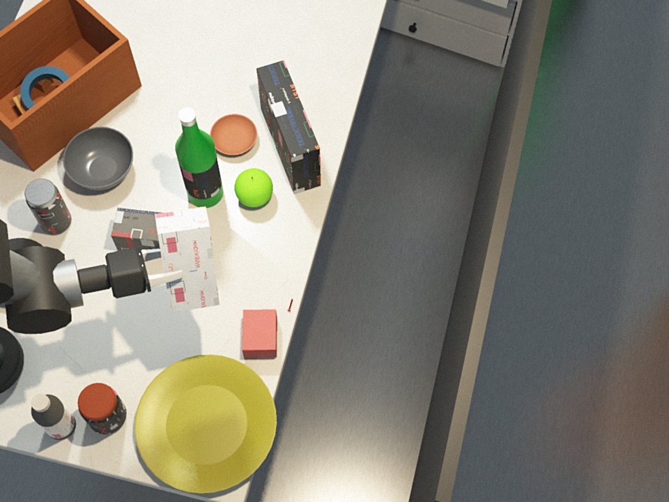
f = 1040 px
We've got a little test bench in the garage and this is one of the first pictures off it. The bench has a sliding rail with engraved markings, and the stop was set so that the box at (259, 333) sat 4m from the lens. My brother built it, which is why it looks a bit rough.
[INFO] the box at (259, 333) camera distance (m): 4
